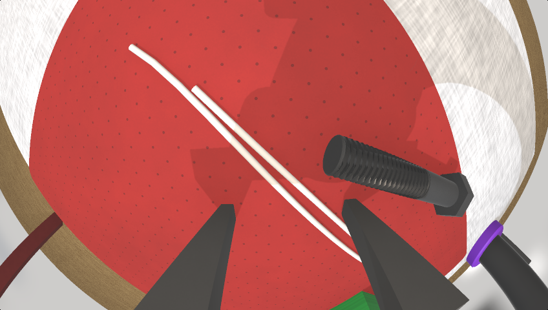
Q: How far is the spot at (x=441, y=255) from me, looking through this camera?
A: Along the camera's viewing axis, the spot at (x=441, y=255) is 15.6 cm out.
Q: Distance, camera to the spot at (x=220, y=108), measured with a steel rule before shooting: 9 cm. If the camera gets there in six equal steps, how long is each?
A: It works out to 1.5 cm.
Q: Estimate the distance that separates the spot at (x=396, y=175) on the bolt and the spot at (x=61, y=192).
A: The spot at (x=396, y=175) on the bolt and the spot at (x=61, y=192) are 26.5 cm apart.
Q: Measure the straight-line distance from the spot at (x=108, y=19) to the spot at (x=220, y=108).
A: The Euclidean distance from the spot at (x=108, y=19) to the spot at (x=220, y=108) measures 9.8 cm.
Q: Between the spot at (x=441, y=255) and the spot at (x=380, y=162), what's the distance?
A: From the spot at (x=441, y=255) to the spot at (x=380, y=162) it is 21.4 cm.
